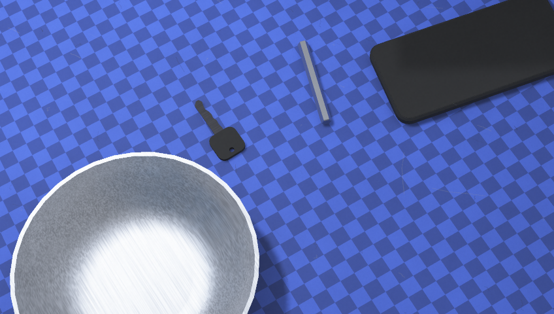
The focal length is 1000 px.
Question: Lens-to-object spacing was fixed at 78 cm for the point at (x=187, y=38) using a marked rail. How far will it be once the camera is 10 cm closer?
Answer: It works out to 68 cm.

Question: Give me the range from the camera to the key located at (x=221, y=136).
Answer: The camera is 73.8 cm from the key located at (x=221, y=136).

